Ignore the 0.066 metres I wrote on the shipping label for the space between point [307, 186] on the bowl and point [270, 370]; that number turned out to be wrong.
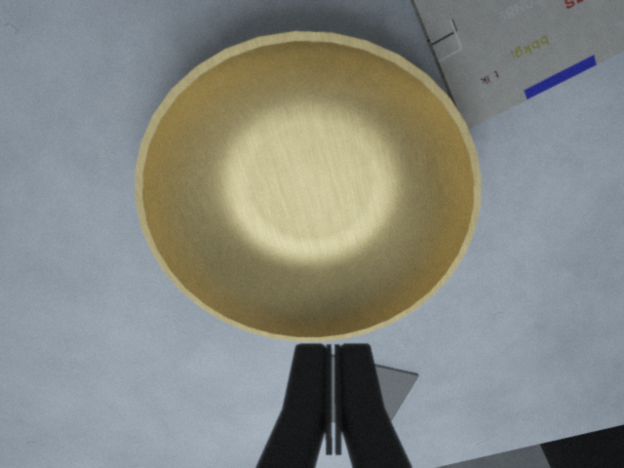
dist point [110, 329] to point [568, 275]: 0.264 metres
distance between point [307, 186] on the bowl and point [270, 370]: 0.131 metres
